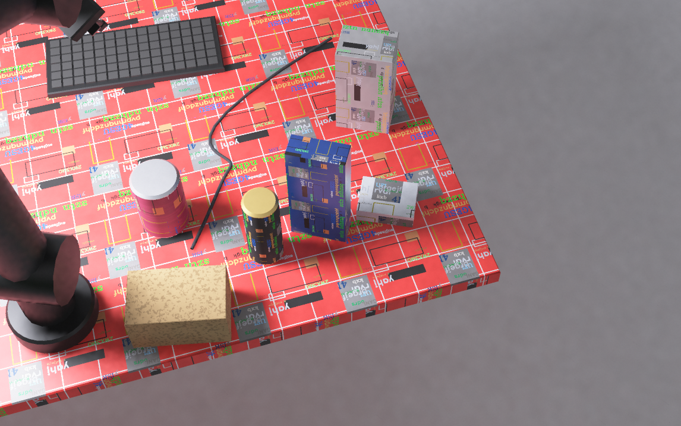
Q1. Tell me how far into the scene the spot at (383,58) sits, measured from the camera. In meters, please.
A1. Approximately 1.44 metres.

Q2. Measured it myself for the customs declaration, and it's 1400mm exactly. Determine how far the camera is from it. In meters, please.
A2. 1.4 metres.

